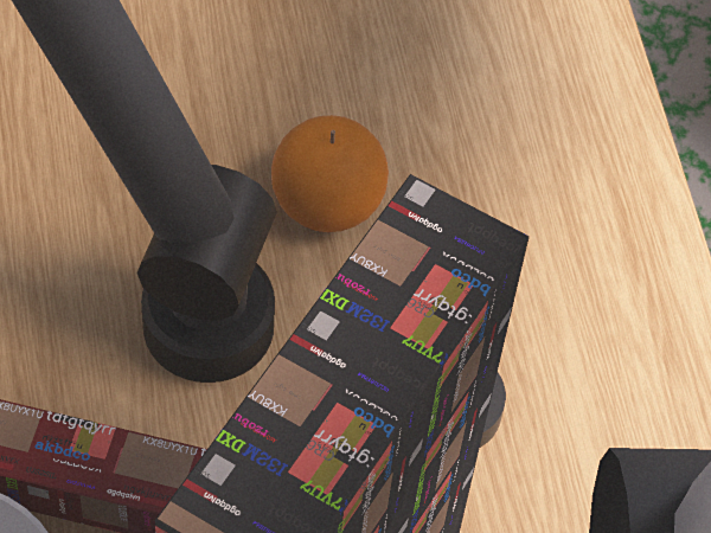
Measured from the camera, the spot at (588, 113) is 50 inches away.
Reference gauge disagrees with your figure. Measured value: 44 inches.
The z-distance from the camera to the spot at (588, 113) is 44 inches.
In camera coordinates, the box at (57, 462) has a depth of 37 inches.
